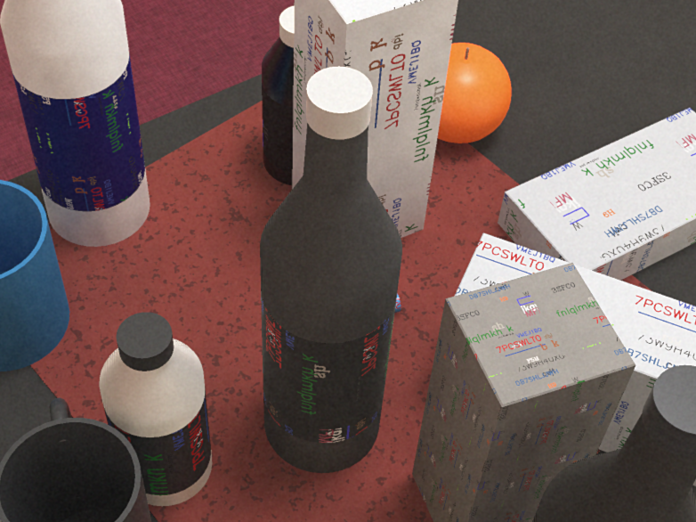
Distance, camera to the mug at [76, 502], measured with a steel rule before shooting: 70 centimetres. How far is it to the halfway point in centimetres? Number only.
35
